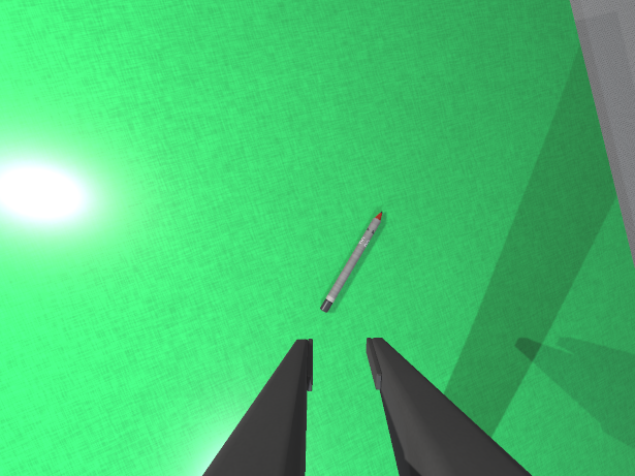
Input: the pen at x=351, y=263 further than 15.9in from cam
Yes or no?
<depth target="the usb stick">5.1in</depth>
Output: no
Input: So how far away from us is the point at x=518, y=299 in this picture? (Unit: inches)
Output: 13.6
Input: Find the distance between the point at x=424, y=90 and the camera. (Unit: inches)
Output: 12.6
